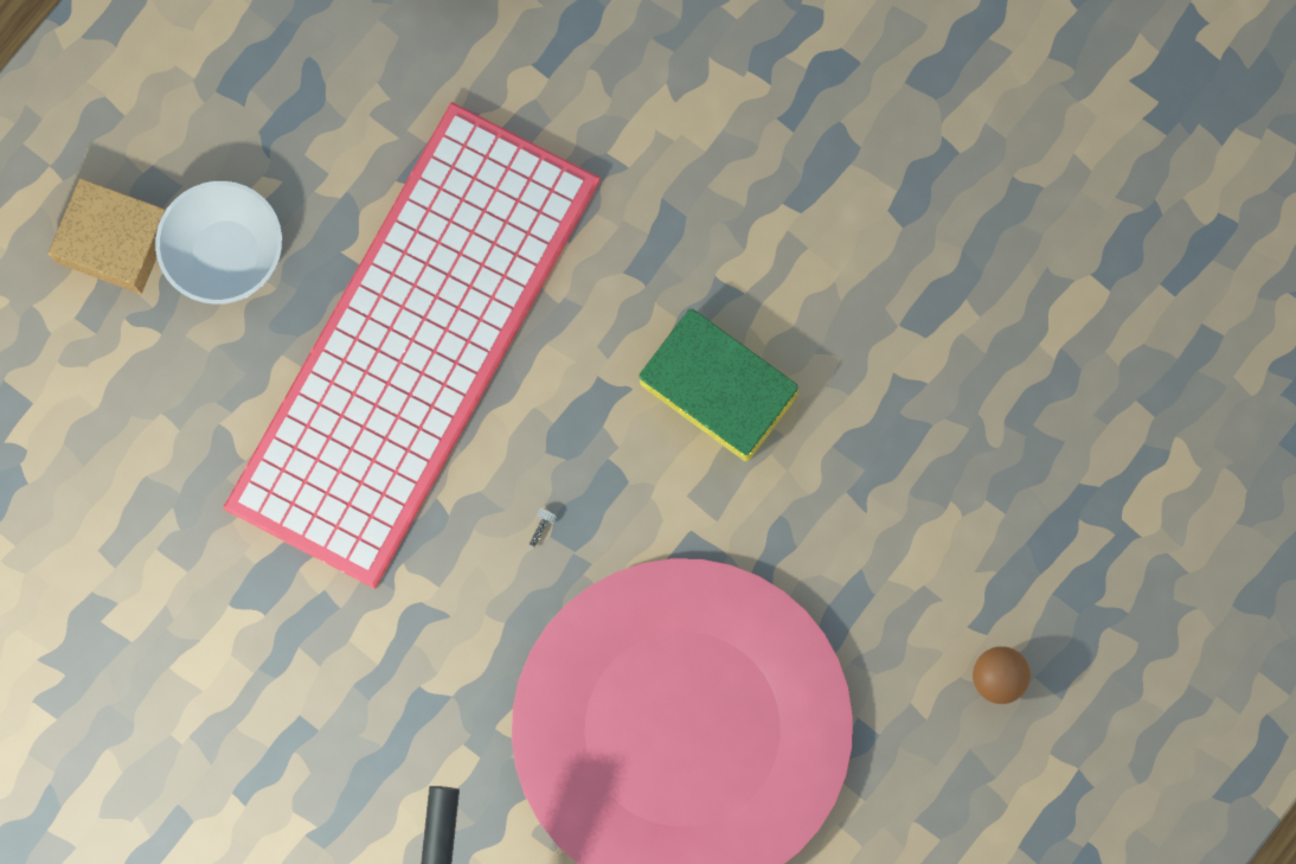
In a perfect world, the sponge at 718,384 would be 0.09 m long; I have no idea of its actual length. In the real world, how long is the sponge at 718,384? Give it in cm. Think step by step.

Depth ≈ 255.8 cm
Edge pixels: (662, 343), (774, 425)
Size in the image = √((774 - 662)² + (425 - 343)²) = 139 px
Focal length ≈ 3410 px
True size = depth × size in the image / focal length = 255.8 × 139 / 3410 = 10.4 cm
